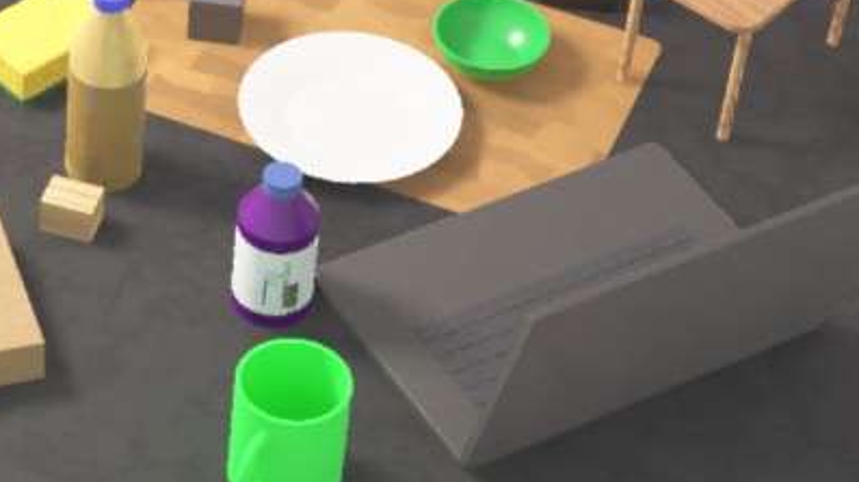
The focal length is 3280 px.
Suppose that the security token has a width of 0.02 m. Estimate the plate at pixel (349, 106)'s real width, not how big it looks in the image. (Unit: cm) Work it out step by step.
Depth: about 274.9 cm
Opposite edges: (241, 106), (459, 106)
Span in pixels = 459 - 241 = 218 px
Physical span = depth * span in pixels / focal length = 274.9 * 218 / 3280 = 18.3 cm
